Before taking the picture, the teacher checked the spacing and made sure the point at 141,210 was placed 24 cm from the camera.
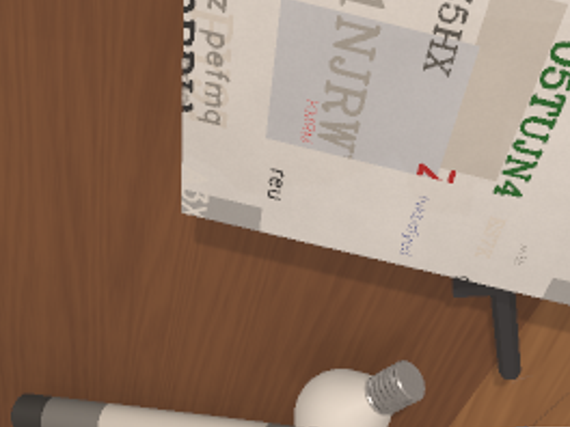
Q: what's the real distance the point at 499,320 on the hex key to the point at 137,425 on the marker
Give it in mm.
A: About 167 millimeters
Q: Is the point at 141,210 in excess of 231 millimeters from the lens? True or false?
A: True
